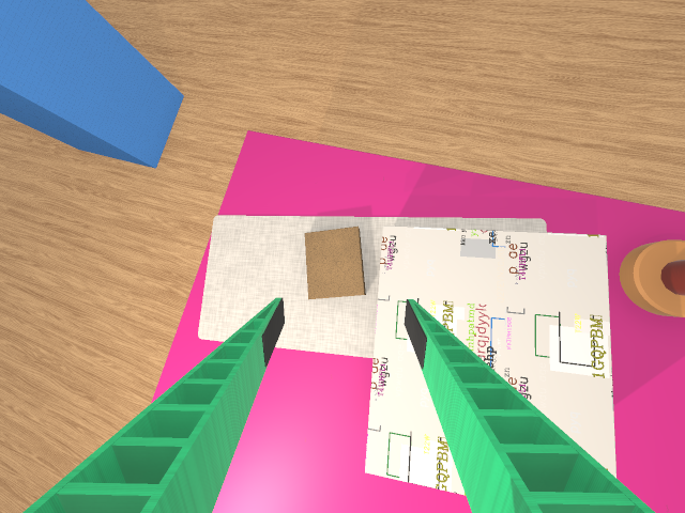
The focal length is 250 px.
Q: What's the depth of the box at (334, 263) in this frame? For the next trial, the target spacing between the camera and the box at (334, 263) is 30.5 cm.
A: Around 36.2 cm.
